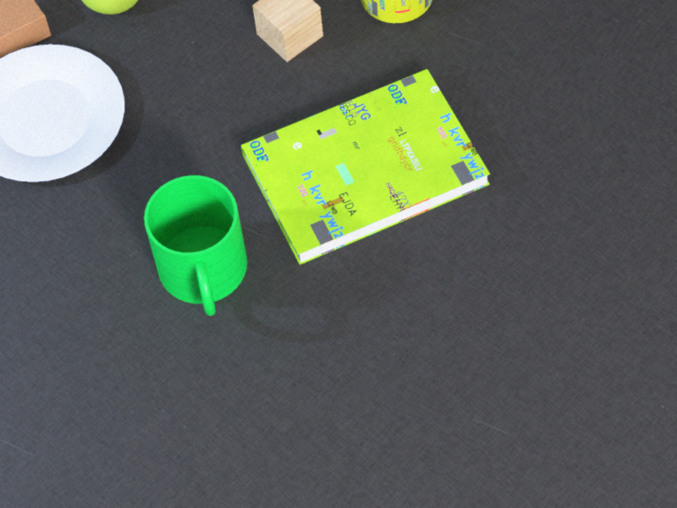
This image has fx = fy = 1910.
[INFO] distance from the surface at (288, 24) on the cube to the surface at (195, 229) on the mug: 0.8 feet
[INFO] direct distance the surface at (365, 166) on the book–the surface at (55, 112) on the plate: 1.1 feet
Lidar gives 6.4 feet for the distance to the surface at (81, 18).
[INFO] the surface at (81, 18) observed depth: 6.4 feet
